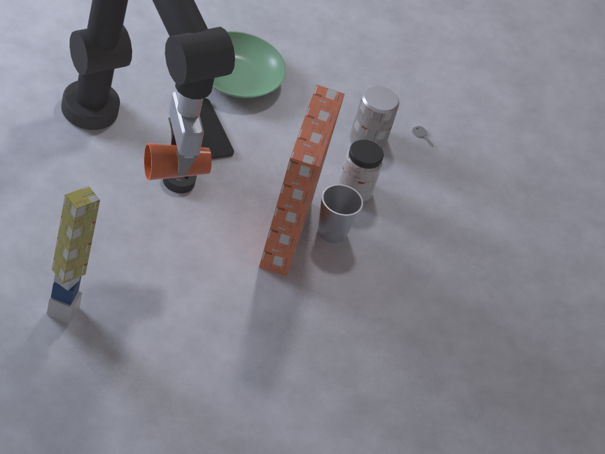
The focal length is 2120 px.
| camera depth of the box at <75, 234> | 11.5 ft. |
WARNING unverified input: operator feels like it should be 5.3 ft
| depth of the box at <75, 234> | 11.5 ft. |
